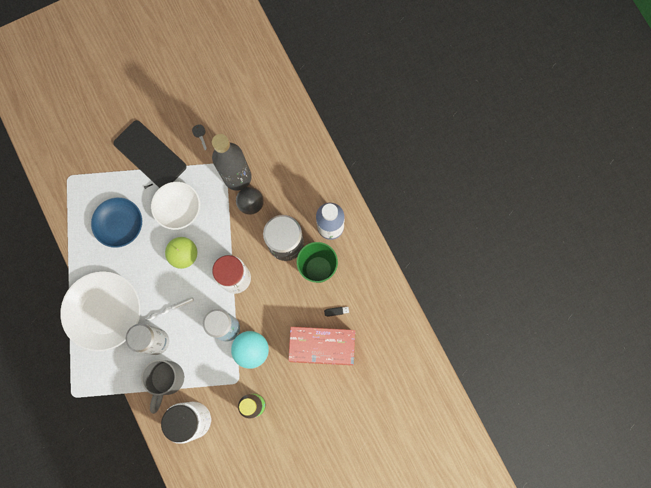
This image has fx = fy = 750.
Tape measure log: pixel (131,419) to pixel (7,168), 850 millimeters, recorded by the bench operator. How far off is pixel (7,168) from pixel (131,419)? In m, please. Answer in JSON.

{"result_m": 0.85}

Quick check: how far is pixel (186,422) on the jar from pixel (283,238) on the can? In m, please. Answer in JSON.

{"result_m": 0.38}

